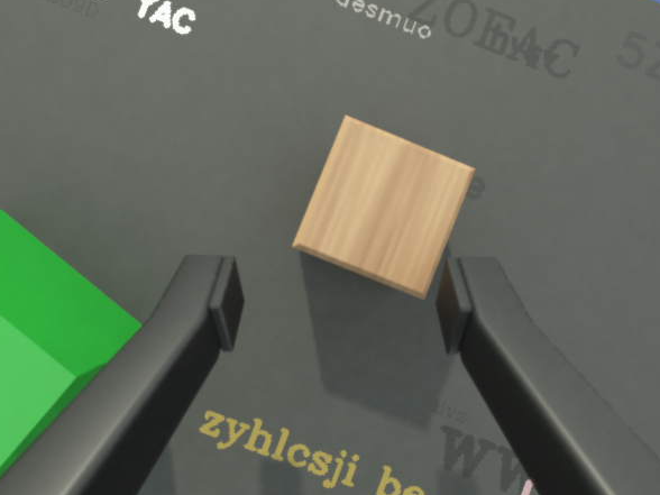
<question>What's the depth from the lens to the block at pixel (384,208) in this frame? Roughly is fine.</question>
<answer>approximately 11 cm</answer>
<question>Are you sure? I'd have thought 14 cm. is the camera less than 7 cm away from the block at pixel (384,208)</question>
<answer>nope</answer>
